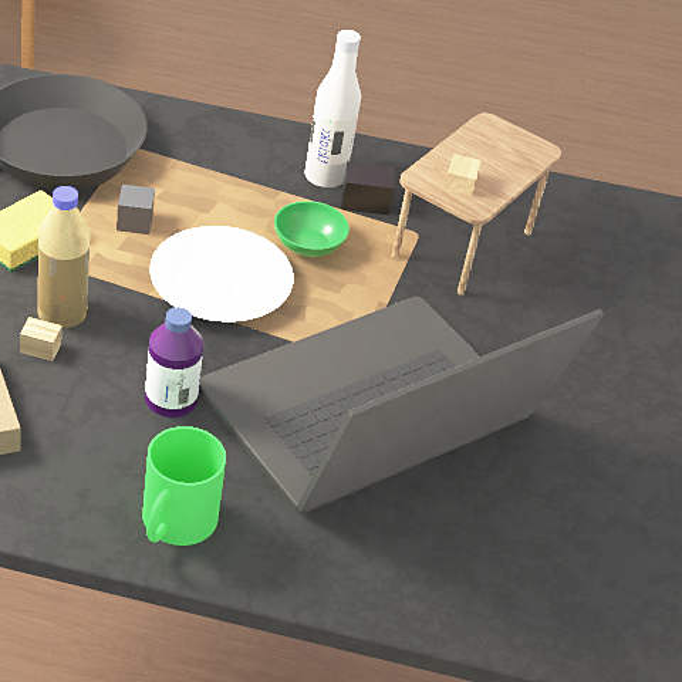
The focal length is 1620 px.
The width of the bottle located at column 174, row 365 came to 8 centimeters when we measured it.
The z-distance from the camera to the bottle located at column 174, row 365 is 239 centimeters.
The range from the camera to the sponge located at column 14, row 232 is 268 centimeters.
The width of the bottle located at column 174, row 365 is 8 centimeters.
